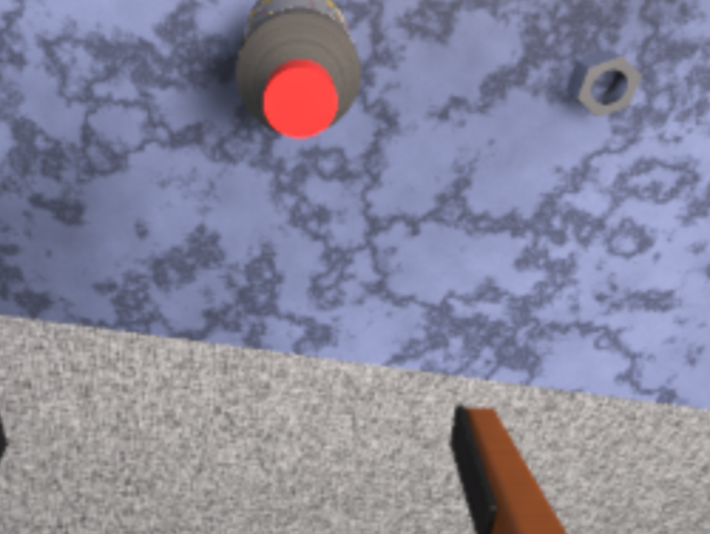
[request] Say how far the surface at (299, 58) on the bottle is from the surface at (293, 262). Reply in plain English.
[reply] About 203 millimetres apart.
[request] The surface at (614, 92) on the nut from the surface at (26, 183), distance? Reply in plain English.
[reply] My estimate is 371 millimetres.
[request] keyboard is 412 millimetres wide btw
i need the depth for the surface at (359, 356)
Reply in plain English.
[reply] Looks like 496 millimetres.
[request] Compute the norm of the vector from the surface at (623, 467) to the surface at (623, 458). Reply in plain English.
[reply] Around 34 millimetres.
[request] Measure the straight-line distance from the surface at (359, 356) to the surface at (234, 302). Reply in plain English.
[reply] It comes to 107 millimetres.
